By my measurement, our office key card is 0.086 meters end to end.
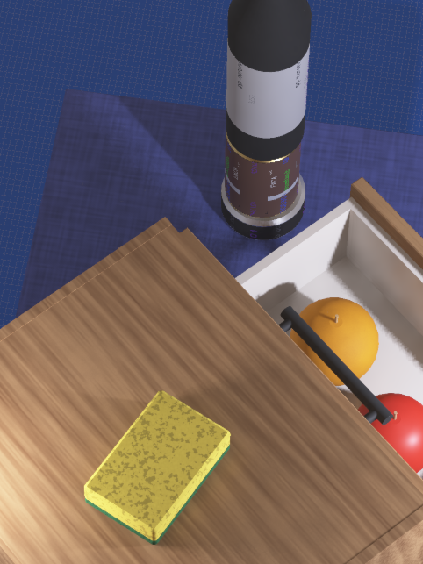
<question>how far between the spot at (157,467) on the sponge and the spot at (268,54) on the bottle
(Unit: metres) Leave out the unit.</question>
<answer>0.6</answer>
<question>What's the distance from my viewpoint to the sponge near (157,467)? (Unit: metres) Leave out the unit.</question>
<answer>1.84</answer>
